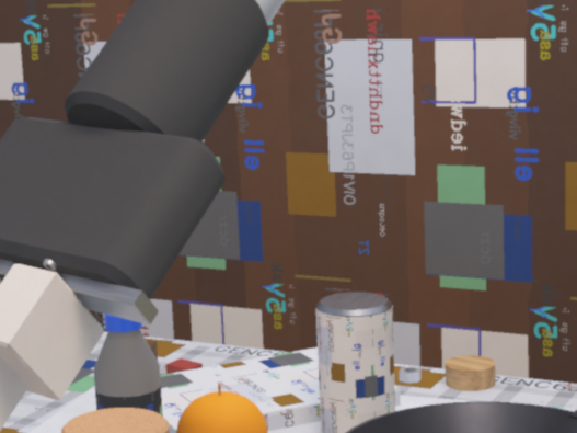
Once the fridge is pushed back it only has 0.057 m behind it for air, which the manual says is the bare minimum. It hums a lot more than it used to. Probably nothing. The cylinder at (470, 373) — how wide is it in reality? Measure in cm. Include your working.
Distance ≈ 145.0 cm
Edges: (446, 373), (494, 373)
Span in the image = 494 - 446 = 48 px
Focal length ≈ 1520 px
Physical span = distance * span in the image / focal length = 145.0 * 48 / 1520 = 4.6 cm
